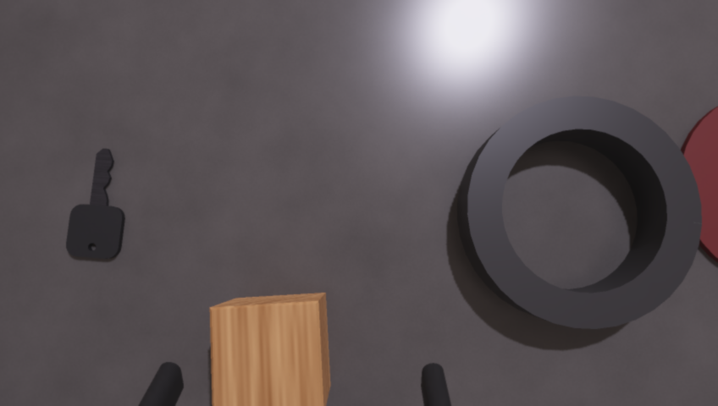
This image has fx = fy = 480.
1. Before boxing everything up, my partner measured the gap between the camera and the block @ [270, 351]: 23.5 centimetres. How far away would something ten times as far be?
Going by the figure you gave, it's 235 centimetres.
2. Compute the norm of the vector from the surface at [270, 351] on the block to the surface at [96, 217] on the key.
It comes to 14.4 centimetres.
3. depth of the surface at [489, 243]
Depth: 26.5 centimetres.
